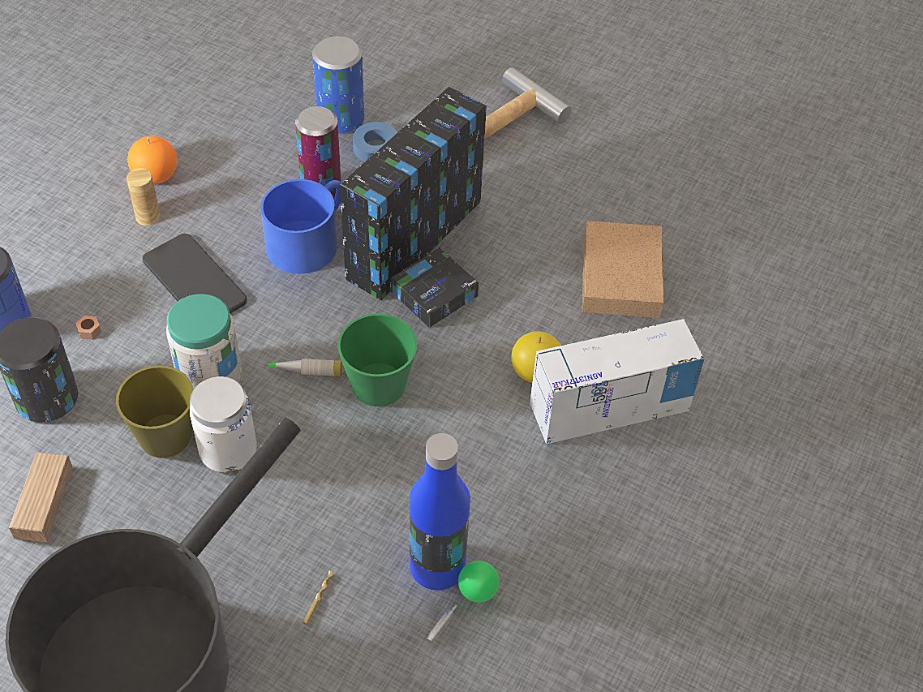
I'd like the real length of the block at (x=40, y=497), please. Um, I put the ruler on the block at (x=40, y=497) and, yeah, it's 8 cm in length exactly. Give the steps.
Real size: about 8.0 cm (your figure)
No estimate is needed, so the answer is 8.0 cm.
